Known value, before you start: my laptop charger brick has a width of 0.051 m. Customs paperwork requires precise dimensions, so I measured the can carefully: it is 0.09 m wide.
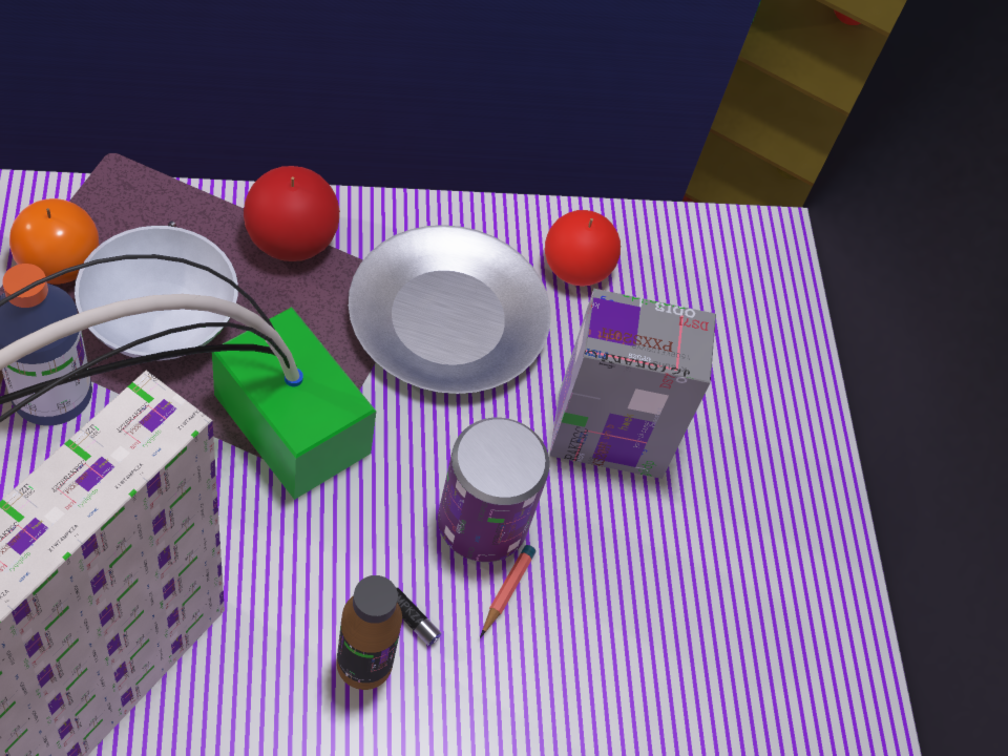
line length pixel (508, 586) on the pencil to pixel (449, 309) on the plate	0.338 m.
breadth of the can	0.09 m.
